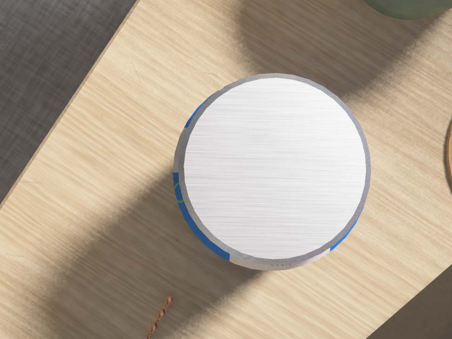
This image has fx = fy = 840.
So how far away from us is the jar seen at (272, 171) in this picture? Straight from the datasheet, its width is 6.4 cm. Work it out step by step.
Real span = 6.4 cm (given)
Edge pixels: (184, 127), (359, 215)
Span in the image = sqrt((359 - 184)^2 + (215 - 127)^2) = 196 px
Depth = focal length * real span / span in the image = 840 * 6.4 / 196 = 27.4 cm
